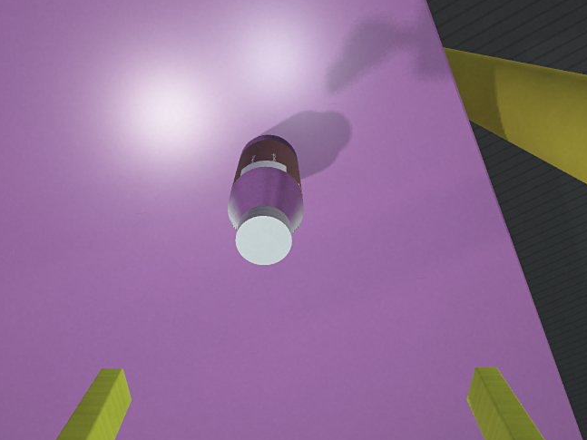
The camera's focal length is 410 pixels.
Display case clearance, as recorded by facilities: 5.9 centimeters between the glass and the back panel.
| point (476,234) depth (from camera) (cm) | 37.3 |
